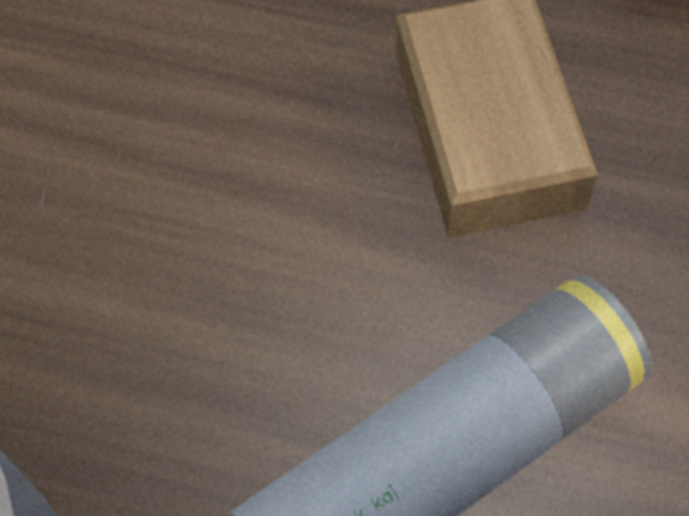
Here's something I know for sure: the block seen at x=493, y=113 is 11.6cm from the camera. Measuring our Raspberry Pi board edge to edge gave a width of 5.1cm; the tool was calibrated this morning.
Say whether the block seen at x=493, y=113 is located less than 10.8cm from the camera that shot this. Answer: No
